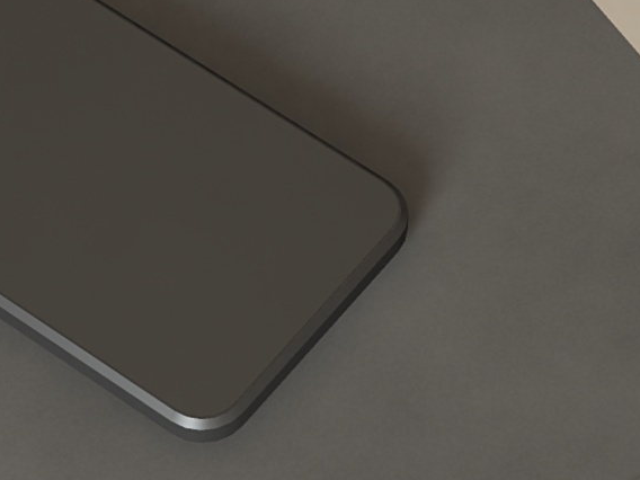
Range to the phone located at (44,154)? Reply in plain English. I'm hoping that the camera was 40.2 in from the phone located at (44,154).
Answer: Looks like 31.2 in.
